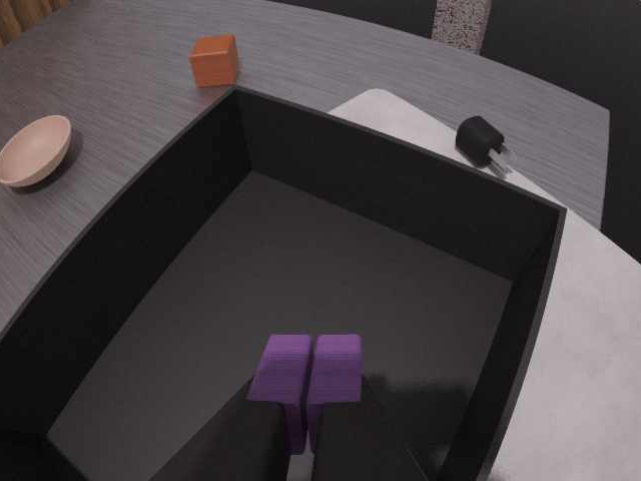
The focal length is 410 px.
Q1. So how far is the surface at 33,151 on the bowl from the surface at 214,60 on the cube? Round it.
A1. around 20 centimeters

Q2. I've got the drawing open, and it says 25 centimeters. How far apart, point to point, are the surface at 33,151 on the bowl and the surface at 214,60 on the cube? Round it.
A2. 25 centimeters

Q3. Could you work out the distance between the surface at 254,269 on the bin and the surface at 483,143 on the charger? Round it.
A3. around 23 centimeters

